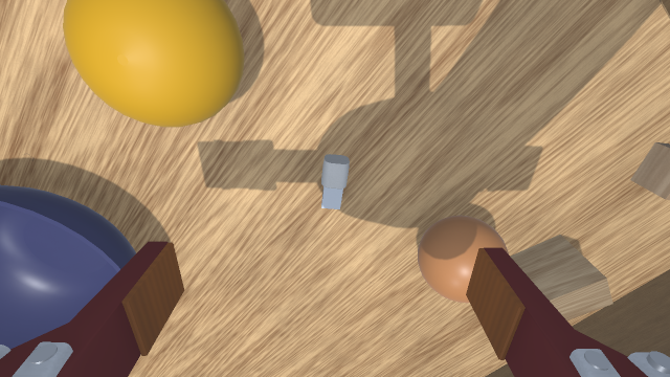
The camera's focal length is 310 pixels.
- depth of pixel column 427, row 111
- 189 mm
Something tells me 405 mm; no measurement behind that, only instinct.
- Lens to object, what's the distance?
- 189 mm
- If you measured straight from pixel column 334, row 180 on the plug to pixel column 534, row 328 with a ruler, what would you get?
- 130 mm
